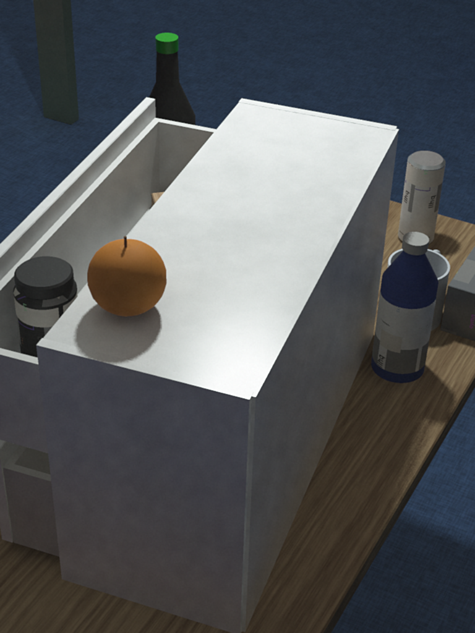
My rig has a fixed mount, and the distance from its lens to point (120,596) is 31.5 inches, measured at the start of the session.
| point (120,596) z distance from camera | 31.5 inches |
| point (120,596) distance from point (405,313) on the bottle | 13.7 inches |
